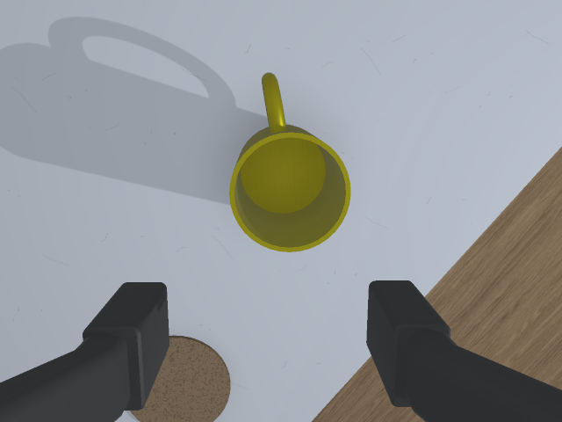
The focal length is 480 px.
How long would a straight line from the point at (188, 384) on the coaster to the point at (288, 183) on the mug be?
roughly 195mm
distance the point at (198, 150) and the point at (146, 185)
roughly 50mm
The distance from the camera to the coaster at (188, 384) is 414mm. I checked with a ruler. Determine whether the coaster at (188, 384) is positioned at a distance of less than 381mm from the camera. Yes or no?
no
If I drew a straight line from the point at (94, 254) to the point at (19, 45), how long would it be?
roughly 165mm
